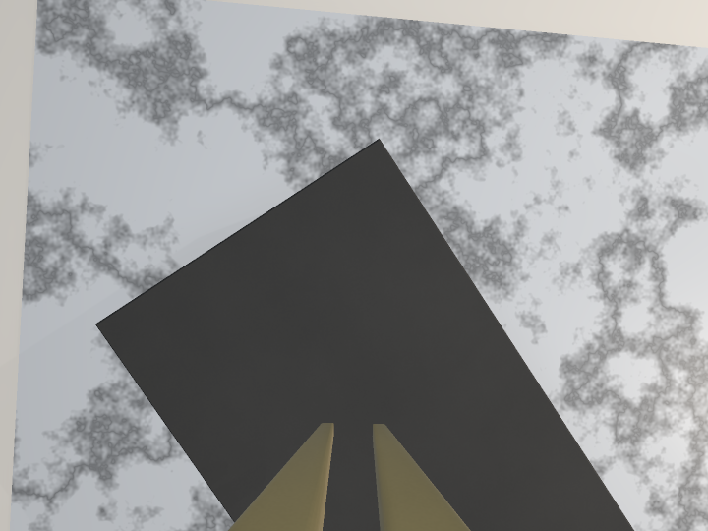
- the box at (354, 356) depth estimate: 16.1 centimetres.
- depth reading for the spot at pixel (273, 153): 22.3 centimetres.
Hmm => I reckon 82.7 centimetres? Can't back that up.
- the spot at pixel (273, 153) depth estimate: 22.3 centimetres.
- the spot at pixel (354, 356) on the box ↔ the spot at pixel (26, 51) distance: 24.9 centimetres.
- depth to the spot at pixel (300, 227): 15.9 centimetres.
